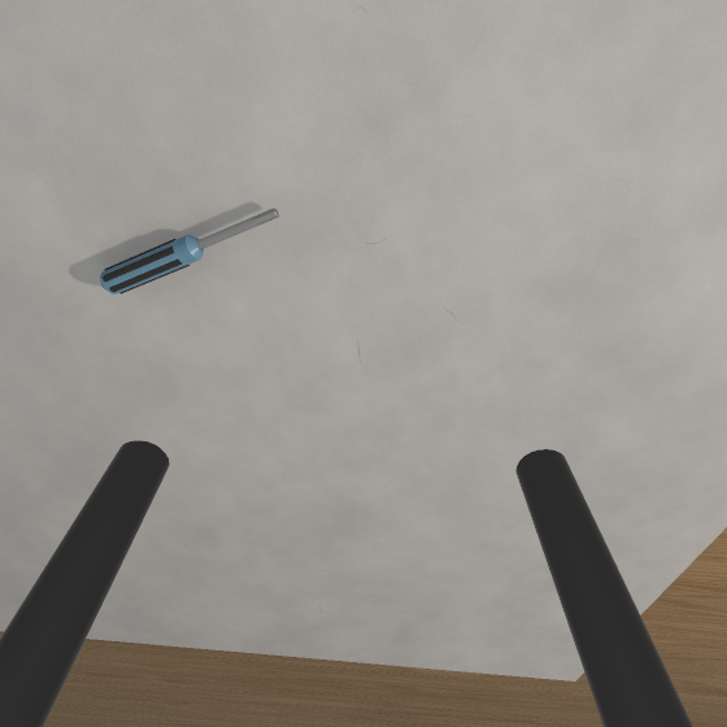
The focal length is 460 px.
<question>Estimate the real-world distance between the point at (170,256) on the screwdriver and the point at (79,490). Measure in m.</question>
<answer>0.215 m.</answer>
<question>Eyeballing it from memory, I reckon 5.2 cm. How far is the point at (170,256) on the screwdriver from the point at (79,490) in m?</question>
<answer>0.215 m.</answer>
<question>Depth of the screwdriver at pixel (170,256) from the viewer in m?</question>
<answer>0.208 m.</answer>
